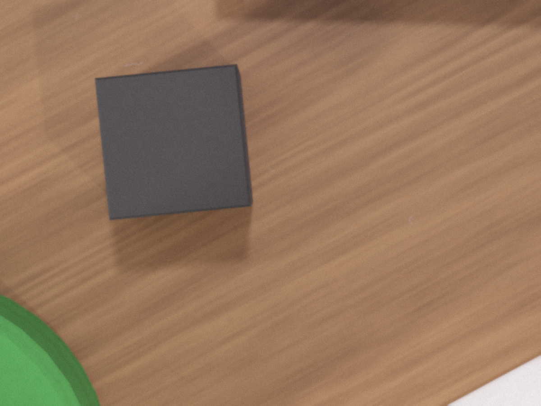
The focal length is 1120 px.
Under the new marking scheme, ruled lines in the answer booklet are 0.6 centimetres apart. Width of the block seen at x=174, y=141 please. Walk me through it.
Depth ~ 34.2 cm
Endpoints: (102, 149), (246, 134)
Apparent size = sqrt((246 - 102)**2 + (149 - 134)**2) = 145 px
Real size = depth * apparent size / focal length = 34.2 * 145 / 1120 = 4.4 cm
